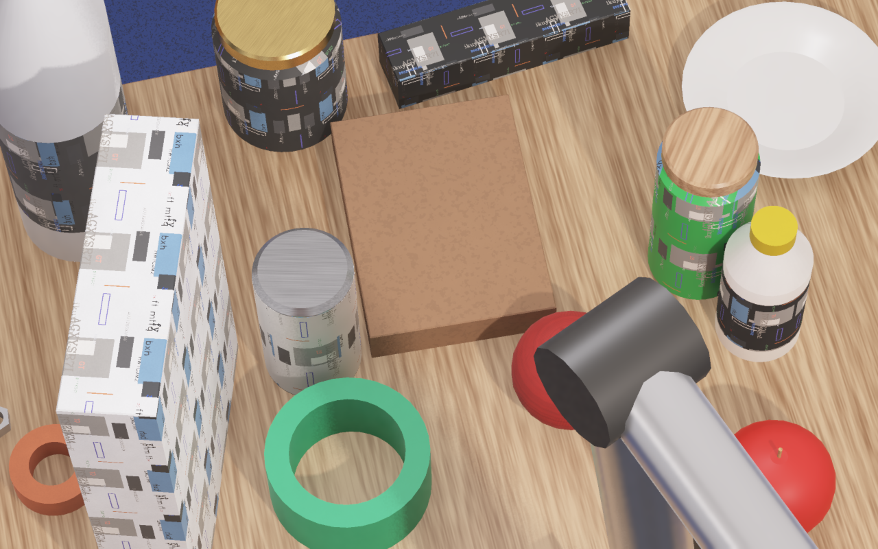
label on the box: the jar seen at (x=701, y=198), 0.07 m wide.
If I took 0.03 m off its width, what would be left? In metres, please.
0.04
